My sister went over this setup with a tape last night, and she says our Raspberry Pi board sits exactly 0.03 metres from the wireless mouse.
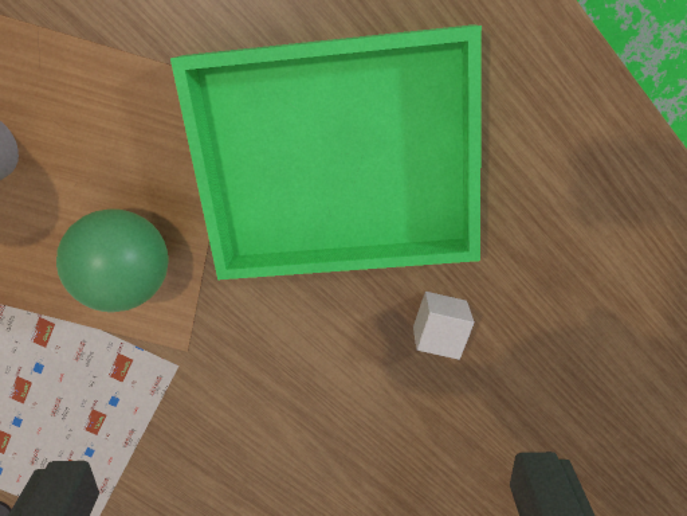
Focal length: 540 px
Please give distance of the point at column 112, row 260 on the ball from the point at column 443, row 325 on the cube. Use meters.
roughly 0.215 m
